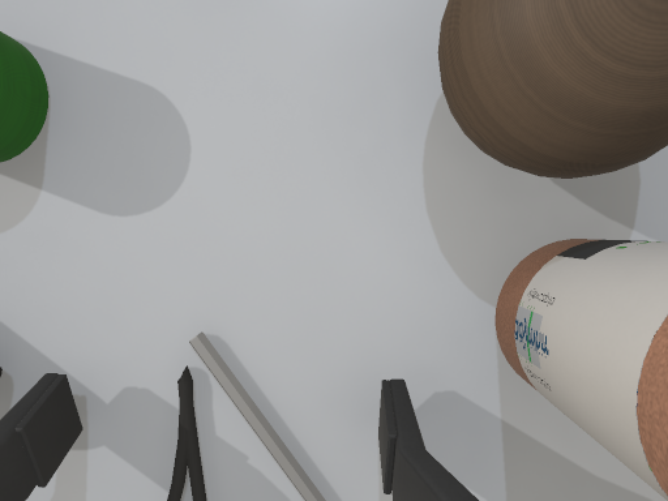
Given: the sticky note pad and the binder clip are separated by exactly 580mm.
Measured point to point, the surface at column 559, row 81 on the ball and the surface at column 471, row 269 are 61mm apart.
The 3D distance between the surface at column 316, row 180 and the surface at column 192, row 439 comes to 80mm.
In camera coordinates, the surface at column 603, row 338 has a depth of 76mm.
